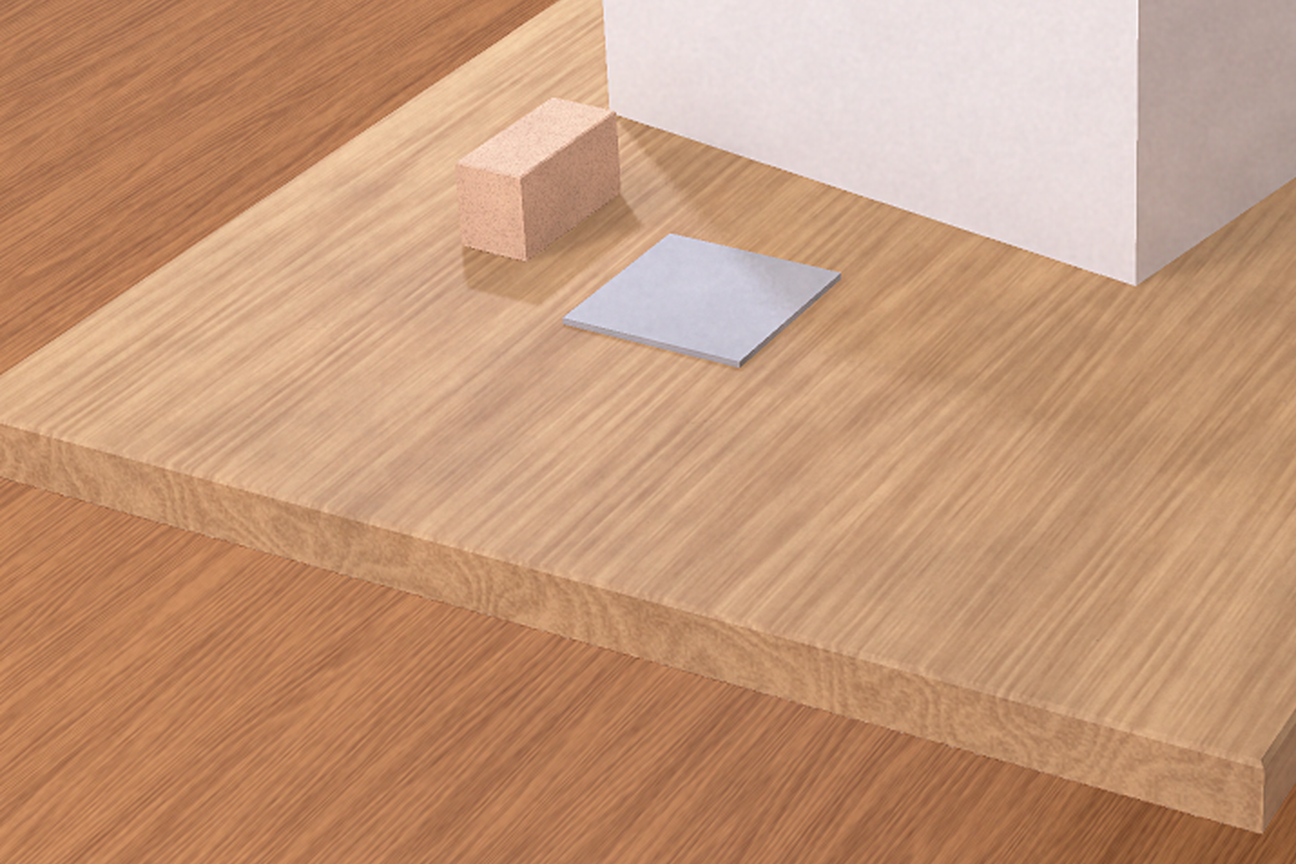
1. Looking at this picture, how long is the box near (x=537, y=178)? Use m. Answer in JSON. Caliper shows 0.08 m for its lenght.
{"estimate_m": 0.08}
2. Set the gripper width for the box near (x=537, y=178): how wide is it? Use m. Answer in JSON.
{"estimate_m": 0.05}
